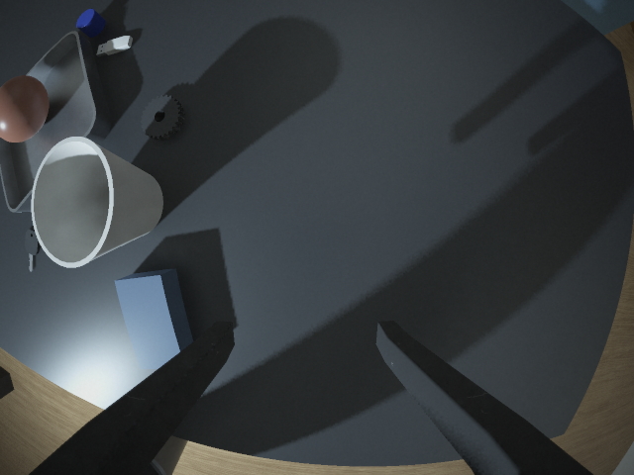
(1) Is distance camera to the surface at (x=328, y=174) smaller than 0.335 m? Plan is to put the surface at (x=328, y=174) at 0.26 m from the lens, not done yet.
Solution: yes
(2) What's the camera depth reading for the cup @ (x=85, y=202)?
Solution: 0.173 m
